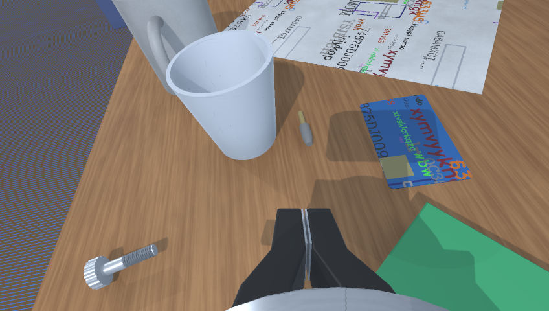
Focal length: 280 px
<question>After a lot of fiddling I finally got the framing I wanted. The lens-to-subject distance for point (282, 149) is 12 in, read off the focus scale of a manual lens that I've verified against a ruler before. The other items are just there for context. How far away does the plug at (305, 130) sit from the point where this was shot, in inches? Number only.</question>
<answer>11.9</answer>
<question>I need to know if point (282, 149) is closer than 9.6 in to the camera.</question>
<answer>No.</answer>
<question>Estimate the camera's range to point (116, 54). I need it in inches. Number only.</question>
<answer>115.2</answer>
